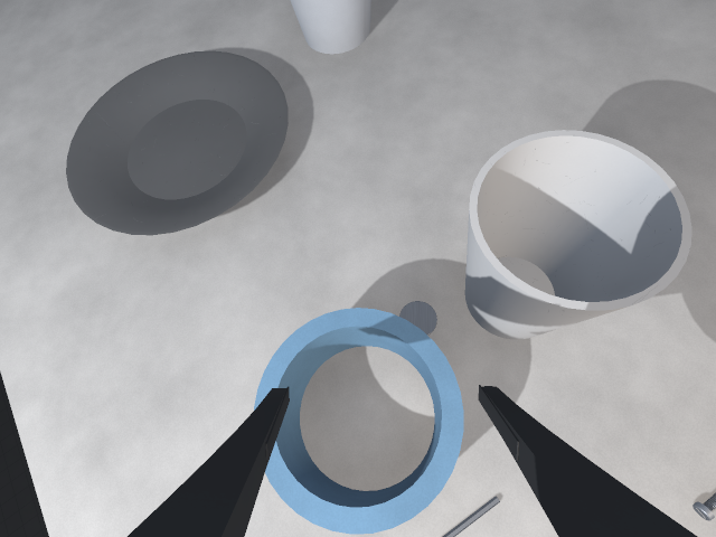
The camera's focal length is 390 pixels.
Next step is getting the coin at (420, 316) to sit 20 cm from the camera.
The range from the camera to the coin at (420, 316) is 23 cm.
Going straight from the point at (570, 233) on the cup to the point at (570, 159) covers 5 cm.
